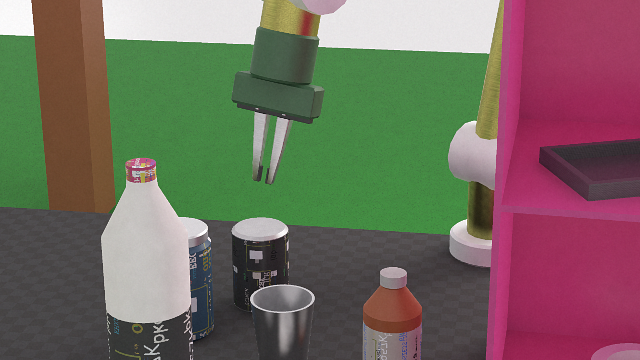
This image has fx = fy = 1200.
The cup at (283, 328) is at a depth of 136.8cm.
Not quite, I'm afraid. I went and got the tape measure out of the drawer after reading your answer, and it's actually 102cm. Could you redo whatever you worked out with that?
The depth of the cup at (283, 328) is 102cm.
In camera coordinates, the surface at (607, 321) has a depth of 110.5cm.
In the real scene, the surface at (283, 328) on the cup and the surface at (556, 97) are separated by 30.9cm, point to point.
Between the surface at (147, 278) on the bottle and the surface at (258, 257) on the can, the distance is 26.7cm.
